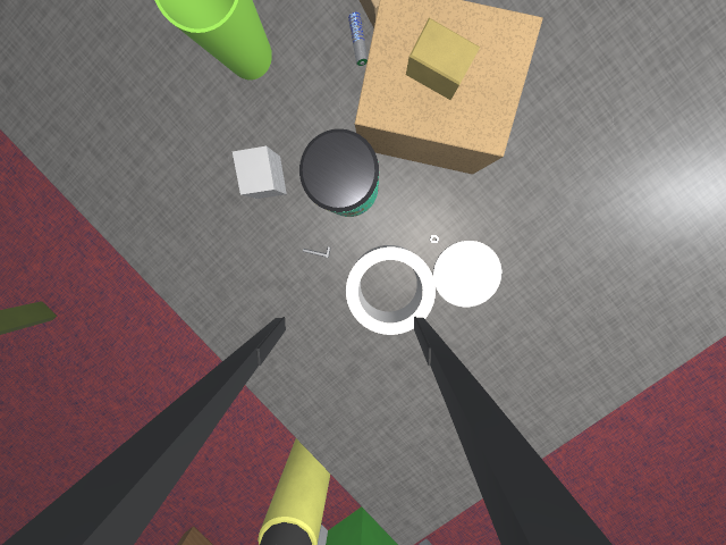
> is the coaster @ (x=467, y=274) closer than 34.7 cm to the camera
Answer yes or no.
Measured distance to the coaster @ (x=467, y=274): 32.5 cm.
yes
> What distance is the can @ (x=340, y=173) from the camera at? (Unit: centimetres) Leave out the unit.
22.6
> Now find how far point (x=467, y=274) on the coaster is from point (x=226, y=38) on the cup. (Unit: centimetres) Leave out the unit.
31.3
